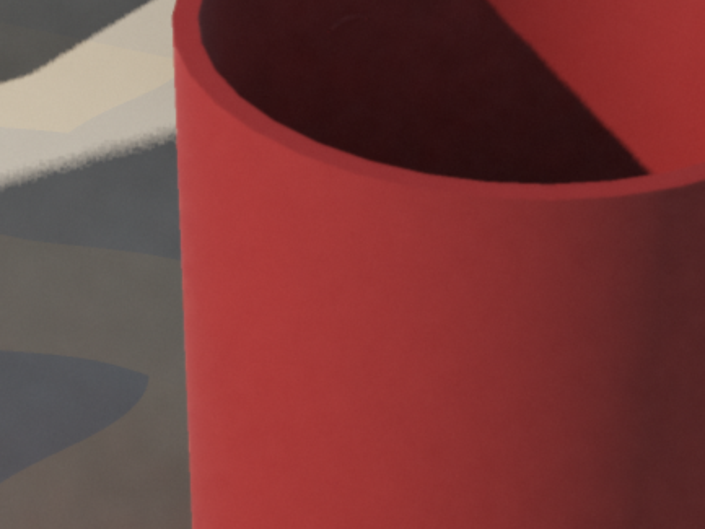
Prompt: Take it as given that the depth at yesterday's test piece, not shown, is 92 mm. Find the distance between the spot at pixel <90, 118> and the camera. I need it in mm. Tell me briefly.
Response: 467 mm or so.

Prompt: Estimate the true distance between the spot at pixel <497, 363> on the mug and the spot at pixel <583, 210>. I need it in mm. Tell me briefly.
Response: Estimated: 21 mm.

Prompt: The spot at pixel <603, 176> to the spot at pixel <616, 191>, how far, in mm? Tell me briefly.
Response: Roughly 85 mm.

